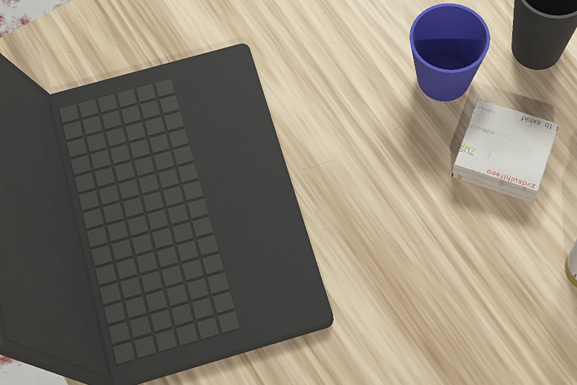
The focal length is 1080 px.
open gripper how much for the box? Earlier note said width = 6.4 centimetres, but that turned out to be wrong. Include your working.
Depth ≈ 100.9 cm
Endpoints: (464, 137), (547, 163)
Span in pixels = √((547 − 464)² + (163 − 137)²) = 87 px
True span = depth × span in pixels / focal length = 100.9 × 87 / 1080 = 8.1 cm
